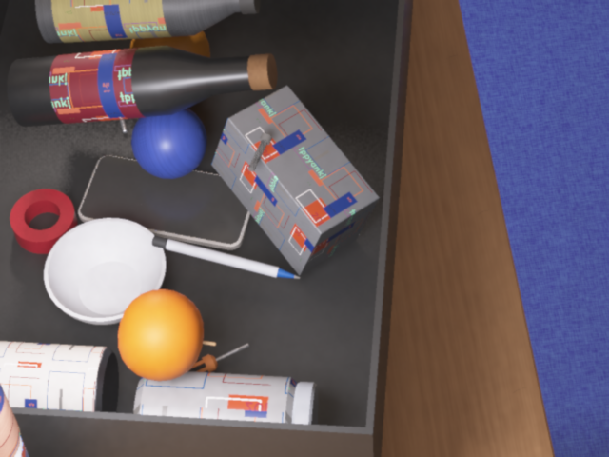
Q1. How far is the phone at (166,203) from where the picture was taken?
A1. 4.8 feet

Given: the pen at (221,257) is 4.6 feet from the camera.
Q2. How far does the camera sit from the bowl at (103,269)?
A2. 4.7 feet

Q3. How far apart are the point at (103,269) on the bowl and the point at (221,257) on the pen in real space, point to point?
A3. 0.4 feet

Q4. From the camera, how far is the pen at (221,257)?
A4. 4.6 feet

